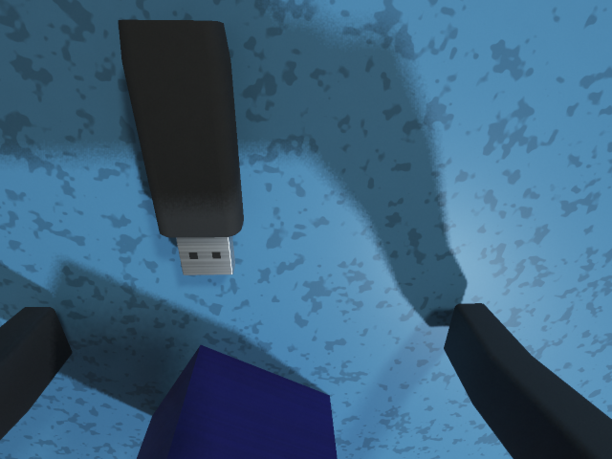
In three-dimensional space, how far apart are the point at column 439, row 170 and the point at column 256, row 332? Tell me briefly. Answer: Around 6.7 centimeters.
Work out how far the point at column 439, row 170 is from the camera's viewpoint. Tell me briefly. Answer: 7.9 centimeters from the camera.
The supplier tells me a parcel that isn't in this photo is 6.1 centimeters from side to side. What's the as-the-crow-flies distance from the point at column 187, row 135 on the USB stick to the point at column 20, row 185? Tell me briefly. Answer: Close to 4.6 centimeters.
